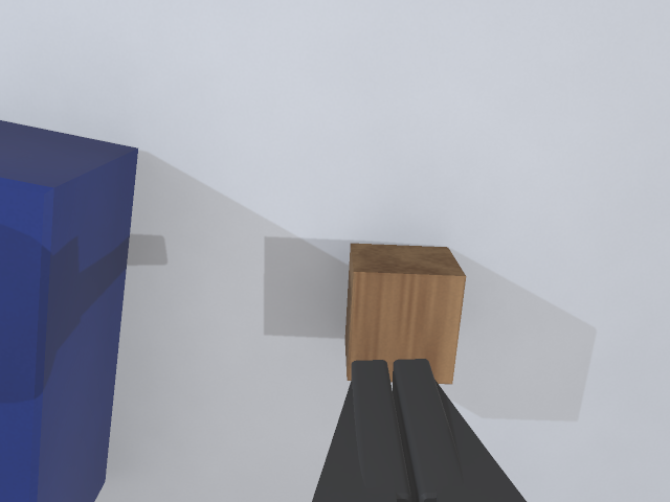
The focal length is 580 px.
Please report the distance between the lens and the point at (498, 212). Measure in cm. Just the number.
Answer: 16.9
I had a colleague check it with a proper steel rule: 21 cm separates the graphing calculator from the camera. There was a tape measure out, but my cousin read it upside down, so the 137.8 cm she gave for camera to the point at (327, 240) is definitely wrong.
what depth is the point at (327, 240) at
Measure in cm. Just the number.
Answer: 17.1
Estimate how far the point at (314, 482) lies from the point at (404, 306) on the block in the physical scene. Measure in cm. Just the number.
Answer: 8.5
